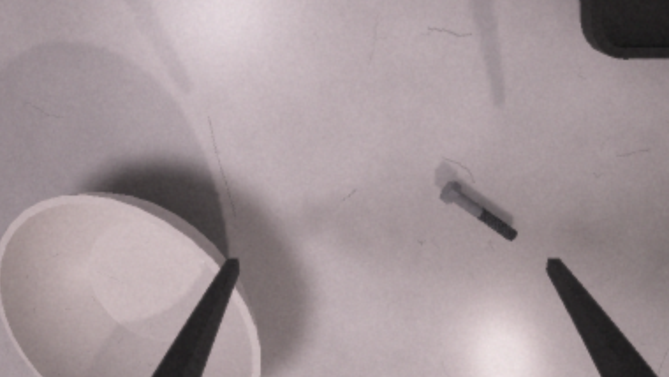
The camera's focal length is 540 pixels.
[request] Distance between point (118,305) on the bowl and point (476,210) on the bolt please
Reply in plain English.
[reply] My estimate is 0.161 meters.
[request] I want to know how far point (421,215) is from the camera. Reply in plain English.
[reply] About 0.203 meters.
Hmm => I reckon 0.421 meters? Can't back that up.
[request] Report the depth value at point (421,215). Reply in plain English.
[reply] Close to 0.203 meters.
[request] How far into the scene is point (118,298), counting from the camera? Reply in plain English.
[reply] It's about 0.226 meters away.
